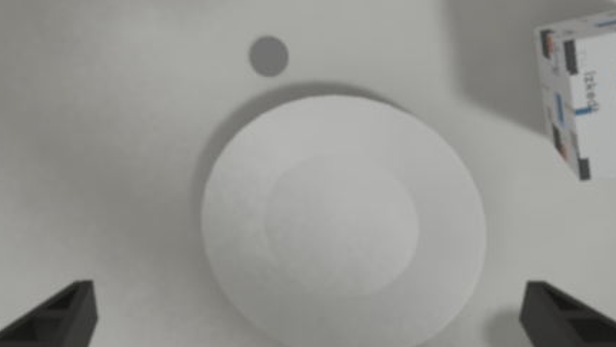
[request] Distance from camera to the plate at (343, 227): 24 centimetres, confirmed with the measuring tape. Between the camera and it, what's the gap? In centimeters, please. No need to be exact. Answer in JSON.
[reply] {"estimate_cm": 24}
